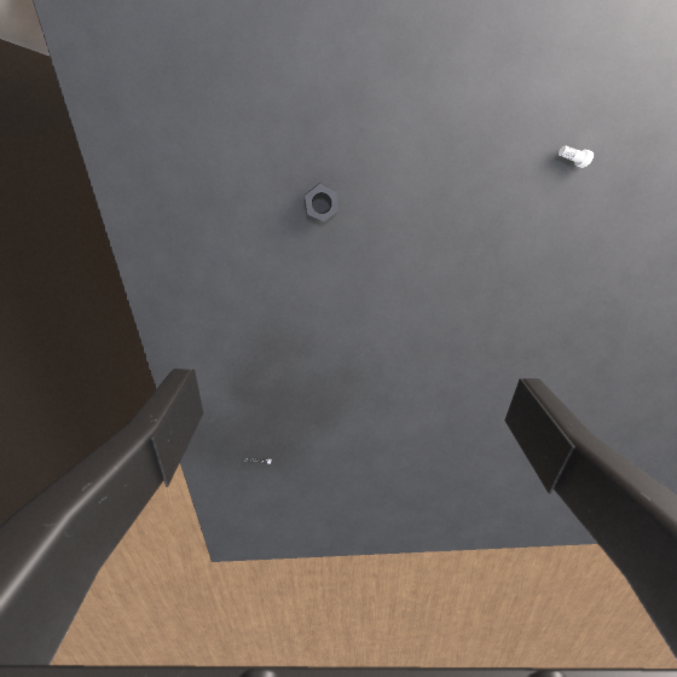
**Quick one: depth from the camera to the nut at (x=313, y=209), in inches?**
14.3

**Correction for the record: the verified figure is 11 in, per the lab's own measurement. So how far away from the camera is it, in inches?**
11

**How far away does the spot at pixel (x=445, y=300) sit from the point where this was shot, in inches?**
13.2

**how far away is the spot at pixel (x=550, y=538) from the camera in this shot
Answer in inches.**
20.3

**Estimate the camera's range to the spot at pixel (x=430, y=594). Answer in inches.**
66.6

